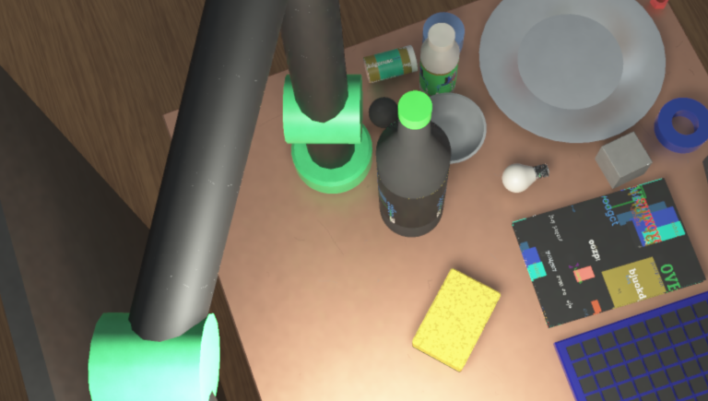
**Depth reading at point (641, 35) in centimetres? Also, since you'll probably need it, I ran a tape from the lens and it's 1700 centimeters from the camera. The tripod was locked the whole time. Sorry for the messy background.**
It looks closer to 117.6 centimeters, so I'd double-check that 1700 centimeters.

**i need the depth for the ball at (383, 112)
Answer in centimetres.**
113.4 centimeters

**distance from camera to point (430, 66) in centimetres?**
108.8 centimeters

